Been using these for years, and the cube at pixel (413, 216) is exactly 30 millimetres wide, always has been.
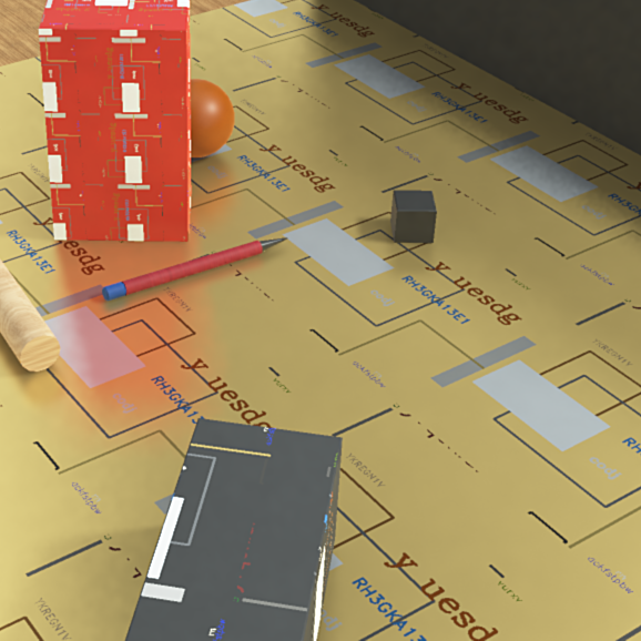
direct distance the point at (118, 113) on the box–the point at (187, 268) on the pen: 111 millimetres
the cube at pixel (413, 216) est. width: 30 millimetres
